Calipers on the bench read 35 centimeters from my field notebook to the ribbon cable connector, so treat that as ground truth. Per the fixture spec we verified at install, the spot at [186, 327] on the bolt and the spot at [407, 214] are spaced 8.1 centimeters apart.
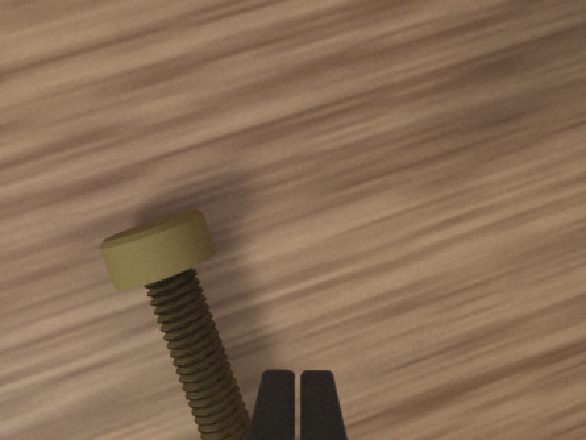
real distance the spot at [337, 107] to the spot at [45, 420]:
13.8 centimeters.
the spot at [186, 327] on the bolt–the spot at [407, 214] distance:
8.1 centimeters.
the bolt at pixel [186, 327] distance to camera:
15.2 centimeters.
